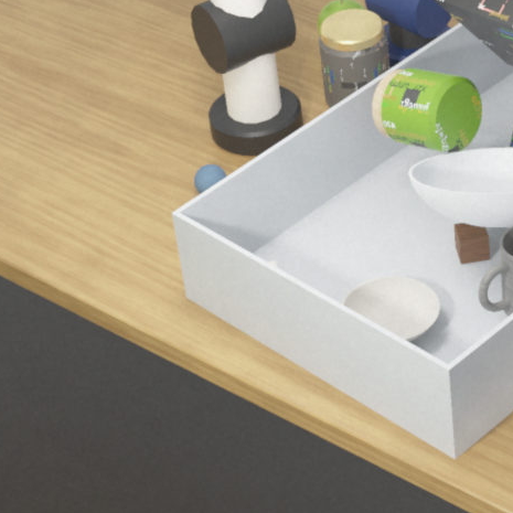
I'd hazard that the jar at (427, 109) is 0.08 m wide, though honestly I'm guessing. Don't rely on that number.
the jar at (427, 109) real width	0.09 m
